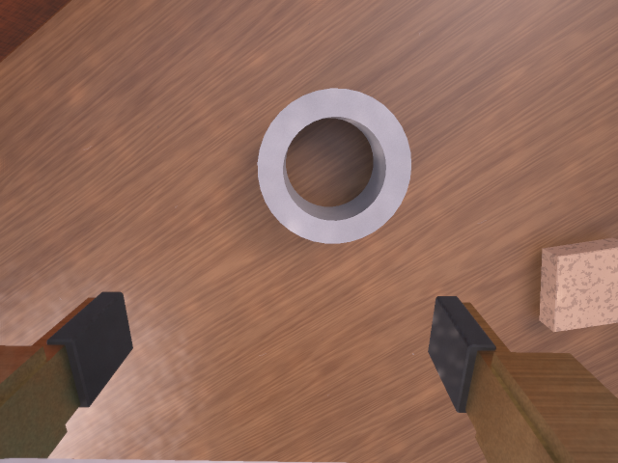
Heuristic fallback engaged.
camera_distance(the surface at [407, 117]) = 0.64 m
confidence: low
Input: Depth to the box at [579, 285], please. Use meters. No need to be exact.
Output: about 0.32 m
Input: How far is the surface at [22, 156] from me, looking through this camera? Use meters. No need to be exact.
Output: about 0.3 m
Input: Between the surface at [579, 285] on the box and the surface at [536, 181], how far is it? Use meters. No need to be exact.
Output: about 0.1 m
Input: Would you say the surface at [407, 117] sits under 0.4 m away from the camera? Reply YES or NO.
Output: YES
